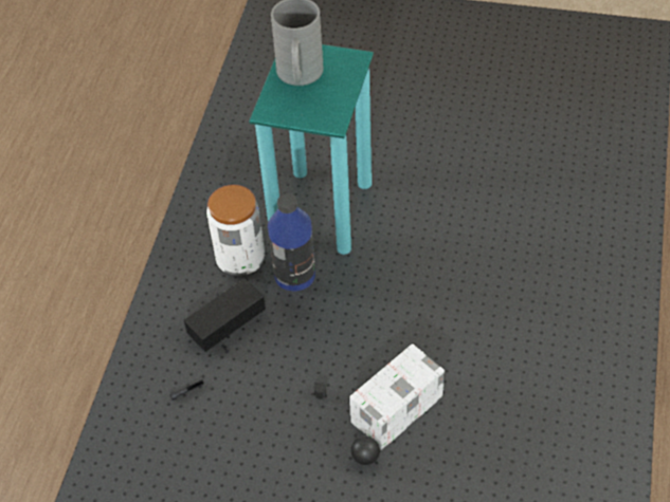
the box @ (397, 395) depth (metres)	1.7
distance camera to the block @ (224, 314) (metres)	1.85
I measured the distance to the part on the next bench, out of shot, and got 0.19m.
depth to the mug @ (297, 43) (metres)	1.71
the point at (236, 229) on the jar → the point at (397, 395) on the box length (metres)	0.37
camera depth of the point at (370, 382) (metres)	1.72
